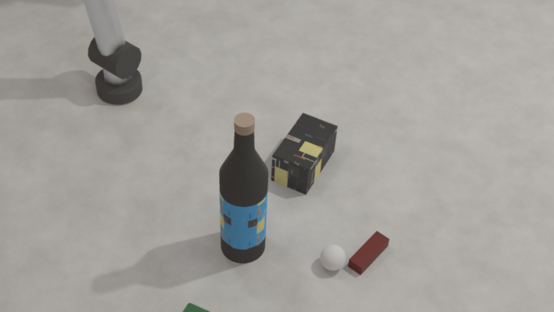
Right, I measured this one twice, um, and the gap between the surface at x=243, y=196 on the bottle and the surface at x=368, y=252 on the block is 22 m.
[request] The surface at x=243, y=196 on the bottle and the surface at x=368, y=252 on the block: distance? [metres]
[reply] I think there's been a mix-up: it looks like 0.26 m, not 22 m.
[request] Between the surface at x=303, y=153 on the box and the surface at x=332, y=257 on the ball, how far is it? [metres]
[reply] Approx. 0.21 m
